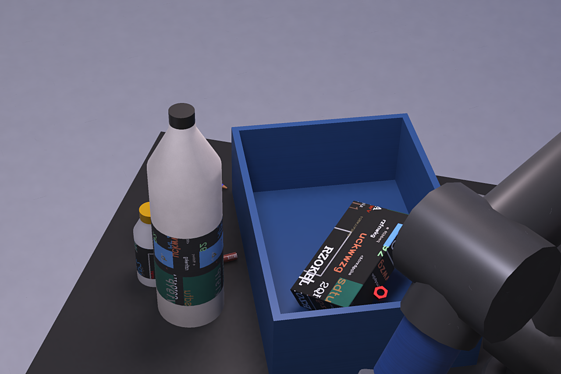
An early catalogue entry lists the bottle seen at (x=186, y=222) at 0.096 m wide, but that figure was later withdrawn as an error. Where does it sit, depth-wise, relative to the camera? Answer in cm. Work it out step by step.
True size ≈ 8.5 cm
Edge pixels: (151, 215), (222, 214)
Apparent size = sqrt((222 - 151)^2 + (215 - 214)^2) = 71 px
Focal length ≈ 1000 px
Distance from the camera = focal length * true size / apparent size = 1000 * 8.5 / 71 = 119.7 cm
